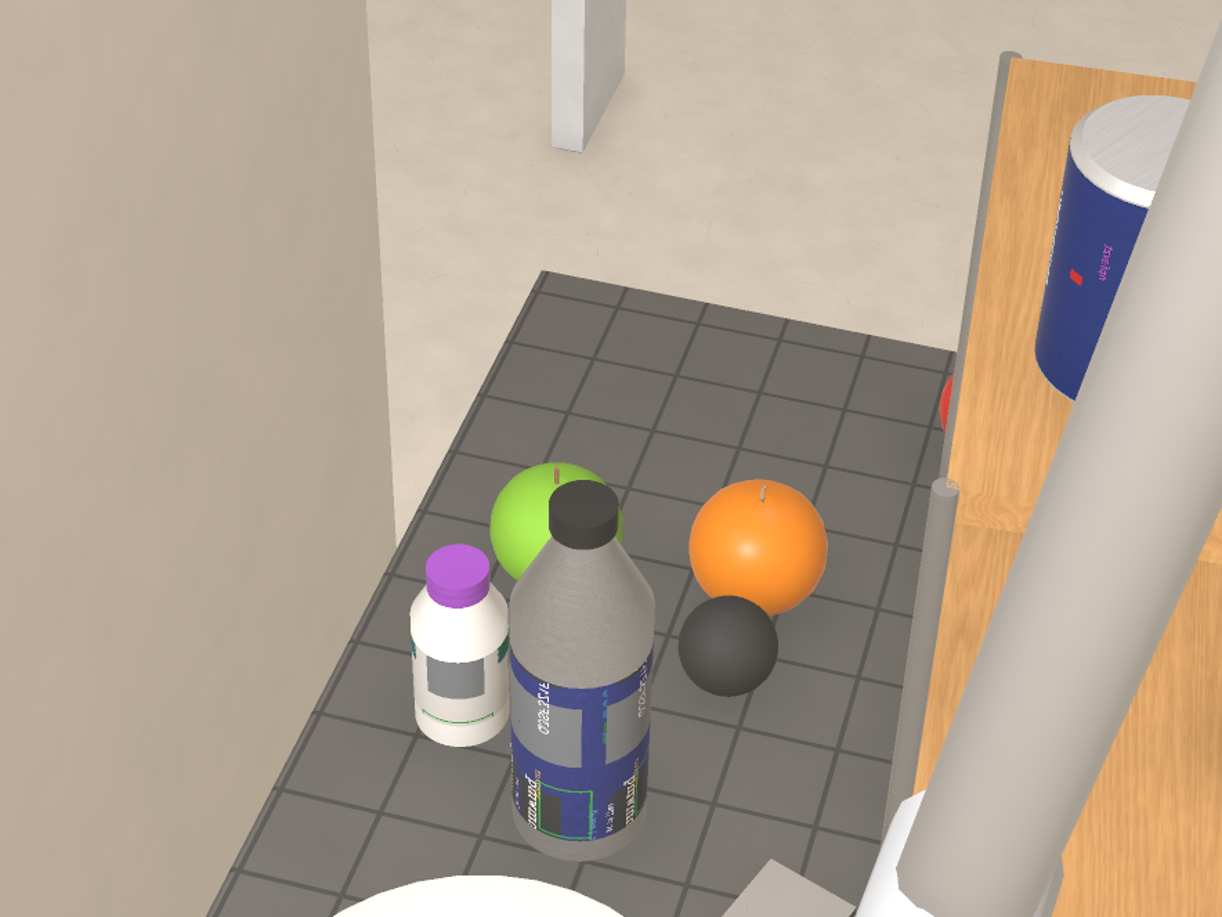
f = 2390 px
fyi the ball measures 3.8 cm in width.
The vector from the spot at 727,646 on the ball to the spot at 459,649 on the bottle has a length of 10.5 cm.
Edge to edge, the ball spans 3.8 cm.
